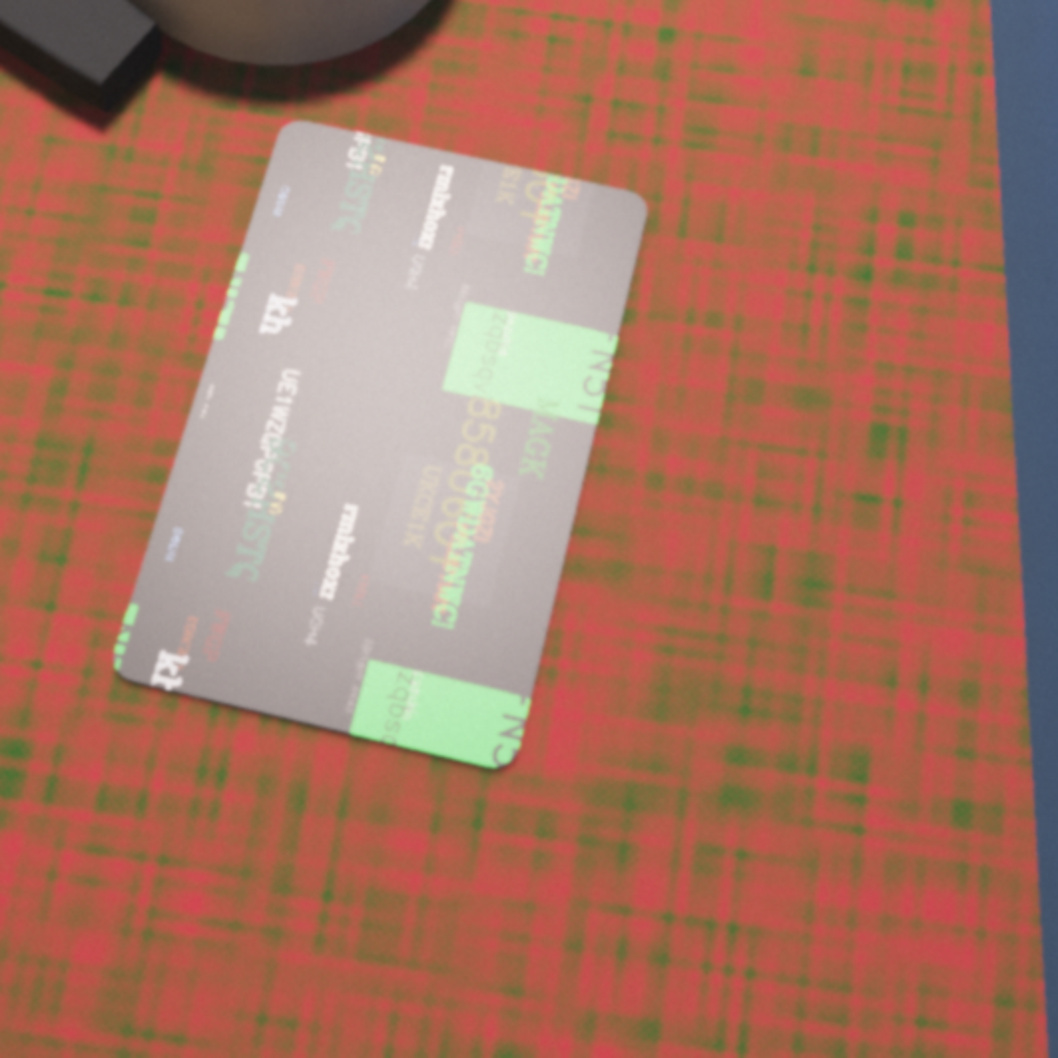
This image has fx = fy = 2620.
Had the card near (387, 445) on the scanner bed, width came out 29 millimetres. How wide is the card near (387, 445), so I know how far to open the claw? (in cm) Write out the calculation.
Real size = 2.9 cm (your figure)
Answer: 2.9 cm
